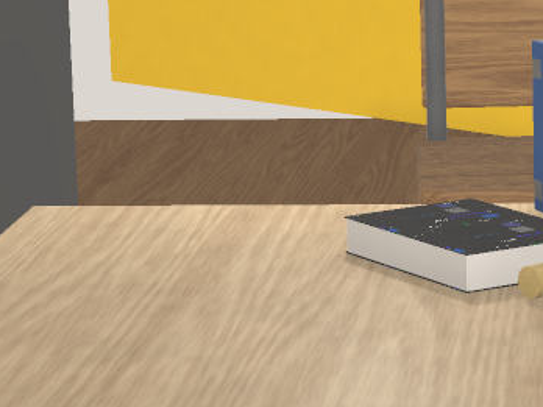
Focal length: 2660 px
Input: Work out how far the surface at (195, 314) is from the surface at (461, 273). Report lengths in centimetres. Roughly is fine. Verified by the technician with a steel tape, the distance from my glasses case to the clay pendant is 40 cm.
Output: 22 cm
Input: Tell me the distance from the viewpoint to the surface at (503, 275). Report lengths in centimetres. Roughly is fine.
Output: 216 cm
